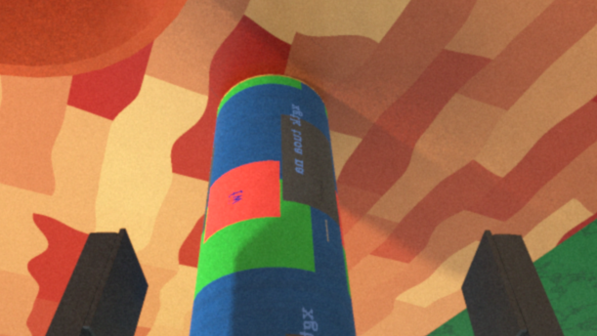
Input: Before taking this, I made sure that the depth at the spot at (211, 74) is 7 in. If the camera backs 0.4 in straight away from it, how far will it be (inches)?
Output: 7.4 in.
